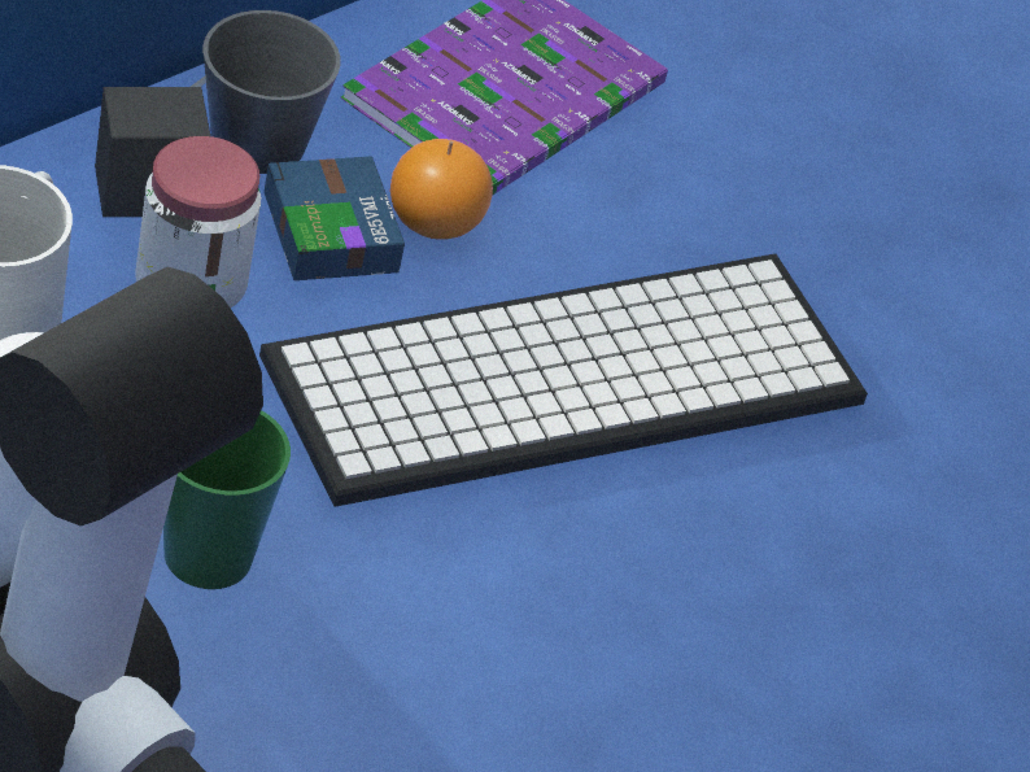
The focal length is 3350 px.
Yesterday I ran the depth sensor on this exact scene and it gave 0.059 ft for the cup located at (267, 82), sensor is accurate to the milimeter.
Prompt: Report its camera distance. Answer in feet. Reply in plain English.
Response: It looks closer to 7.3 ft, so I'd double-check that 0.059 ft.

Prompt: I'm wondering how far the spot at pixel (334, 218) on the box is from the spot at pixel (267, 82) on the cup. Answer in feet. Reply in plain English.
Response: Approximately 0.4 ft.

